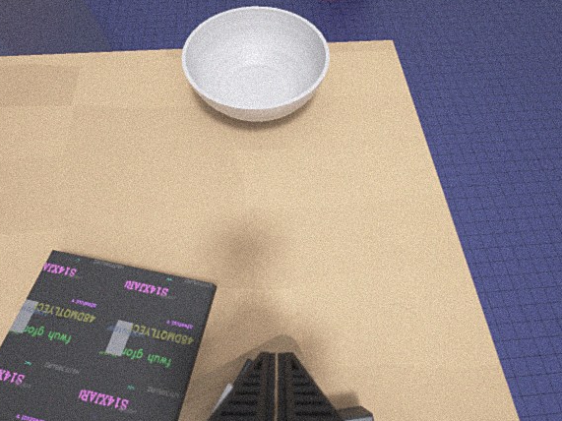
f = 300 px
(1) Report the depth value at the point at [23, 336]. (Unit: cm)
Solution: 18.7 cm.
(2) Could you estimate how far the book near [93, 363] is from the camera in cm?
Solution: 18.1 cm.
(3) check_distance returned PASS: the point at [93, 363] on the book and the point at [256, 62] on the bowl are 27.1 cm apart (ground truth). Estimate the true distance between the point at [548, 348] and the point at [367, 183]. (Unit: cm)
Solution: 120.5 cm.
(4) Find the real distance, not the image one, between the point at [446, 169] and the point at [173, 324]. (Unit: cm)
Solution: 135.8 cm.
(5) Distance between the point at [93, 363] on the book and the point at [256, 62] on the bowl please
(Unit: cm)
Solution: 27.1 cm.
